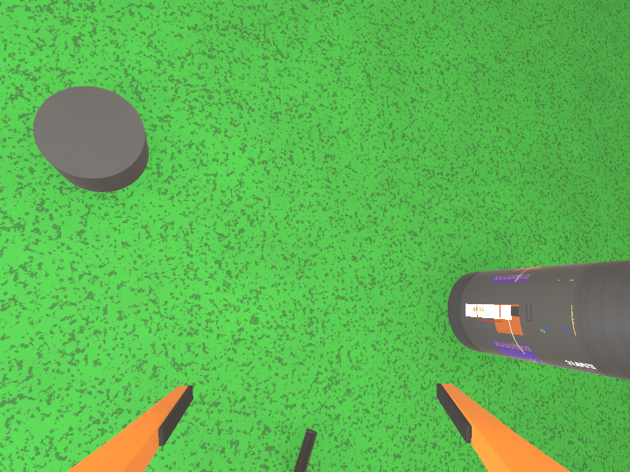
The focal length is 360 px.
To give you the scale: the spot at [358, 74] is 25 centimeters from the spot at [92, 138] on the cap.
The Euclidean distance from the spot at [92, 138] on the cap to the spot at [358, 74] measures 25 centimeters.
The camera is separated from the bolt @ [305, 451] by 28 centimeters.
